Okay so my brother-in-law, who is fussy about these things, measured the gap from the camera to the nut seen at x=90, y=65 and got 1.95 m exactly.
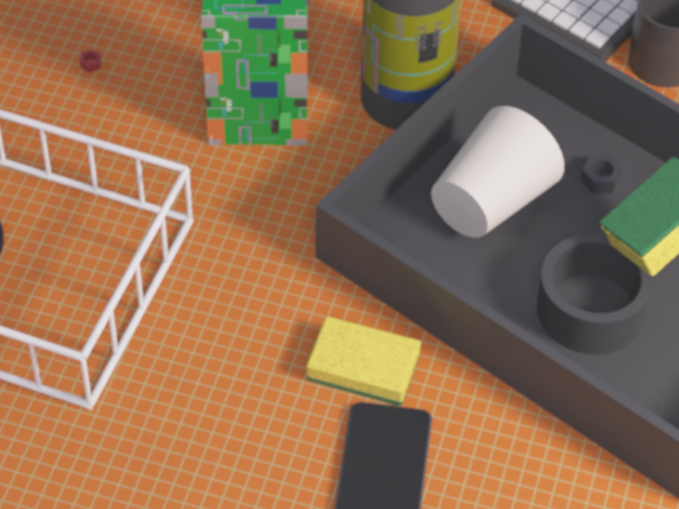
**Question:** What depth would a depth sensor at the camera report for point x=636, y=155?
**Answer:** 1.9 m

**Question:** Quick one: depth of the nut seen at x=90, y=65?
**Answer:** 1.95 m

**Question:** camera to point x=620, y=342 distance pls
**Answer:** 1.76 m

